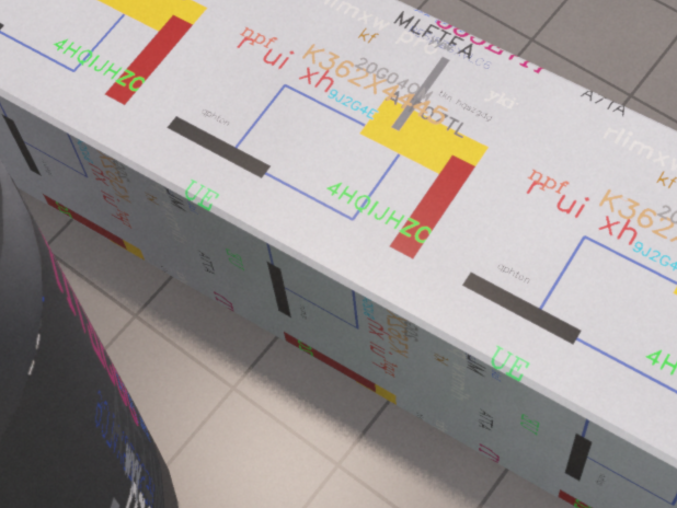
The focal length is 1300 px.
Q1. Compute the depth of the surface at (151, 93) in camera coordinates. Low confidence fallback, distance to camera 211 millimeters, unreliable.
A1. approximately 201 millimeters

